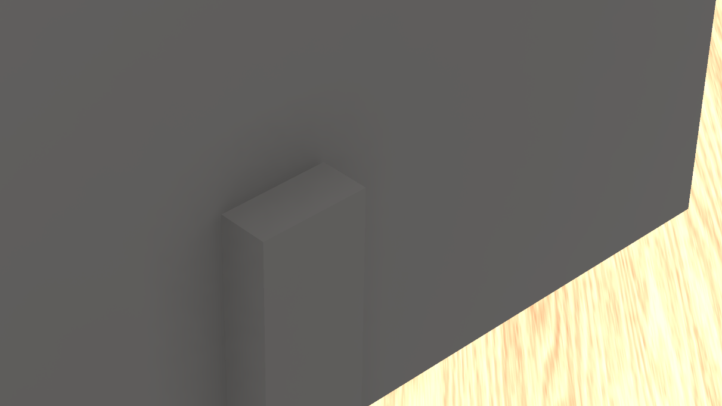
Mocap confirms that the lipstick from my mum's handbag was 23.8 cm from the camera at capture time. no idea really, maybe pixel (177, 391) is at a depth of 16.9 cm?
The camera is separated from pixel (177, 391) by 82.9 cm.
